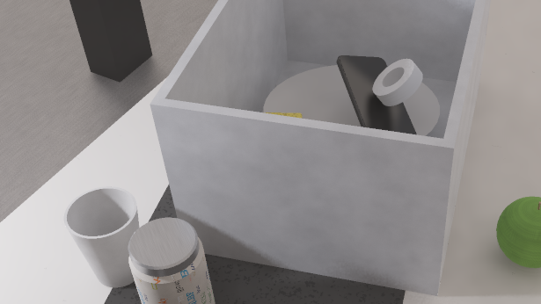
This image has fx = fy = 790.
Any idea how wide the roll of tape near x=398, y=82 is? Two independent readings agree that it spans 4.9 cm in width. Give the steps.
Physical size = 4.9 cm (as stated)
There's nothing to calculate: the width is 4.9 cm.
